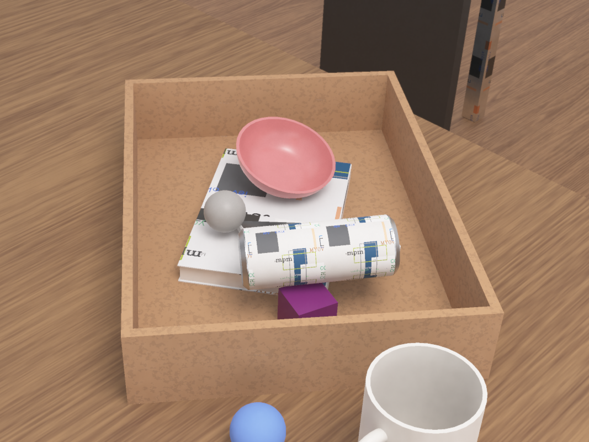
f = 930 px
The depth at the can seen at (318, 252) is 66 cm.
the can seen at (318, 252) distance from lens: 66 cm
